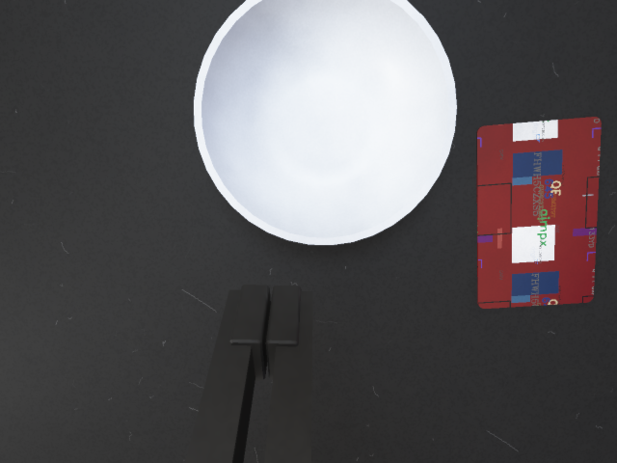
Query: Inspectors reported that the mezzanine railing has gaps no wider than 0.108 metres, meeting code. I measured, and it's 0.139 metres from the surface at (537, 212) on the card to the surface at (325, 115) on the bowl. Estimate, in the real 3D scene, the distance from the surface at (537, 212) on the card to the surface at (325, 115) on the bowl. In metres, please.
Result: 0.139
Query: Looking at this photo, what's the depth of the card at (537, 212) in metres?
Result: 0.221
